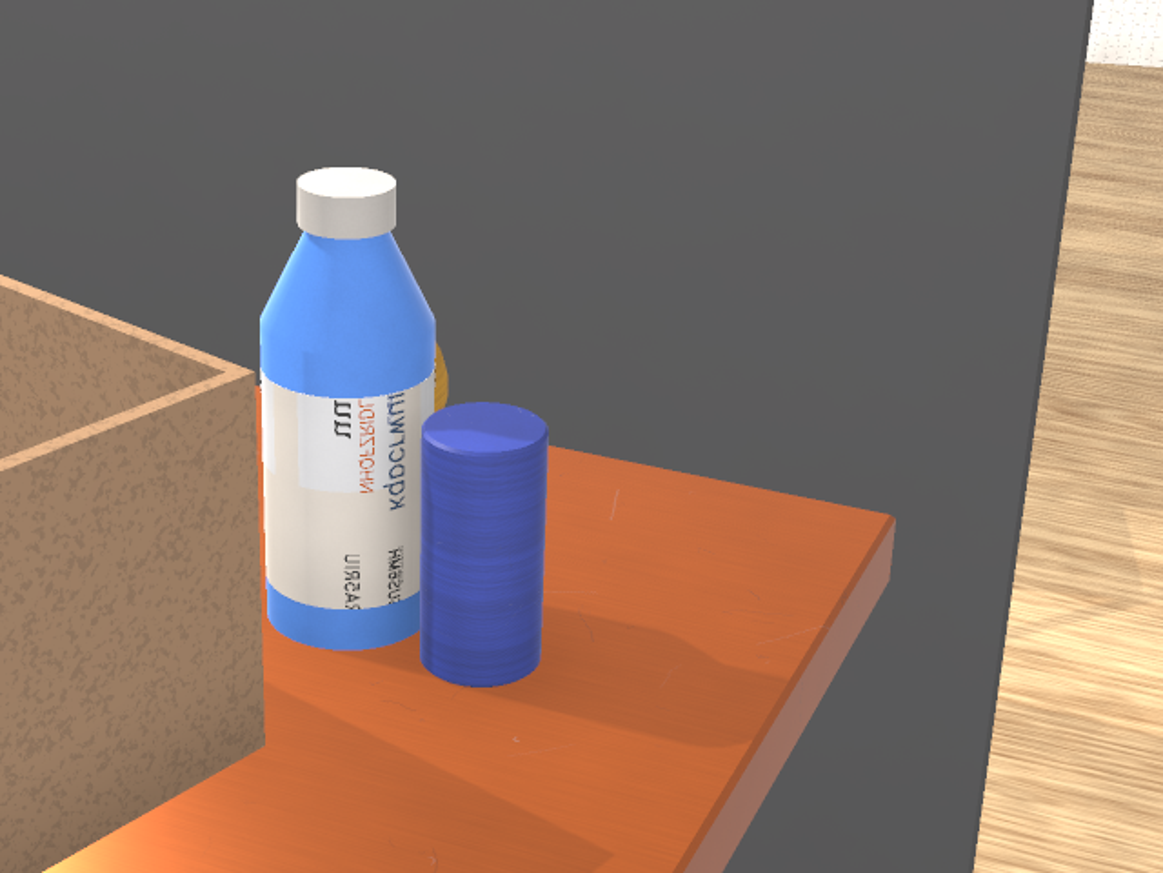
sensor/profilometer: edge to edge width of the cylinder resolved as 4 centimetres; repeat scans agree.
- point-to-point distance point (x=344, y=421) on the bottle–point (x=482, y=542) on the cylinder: 6 centimetres
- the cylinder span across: 4 centimetres
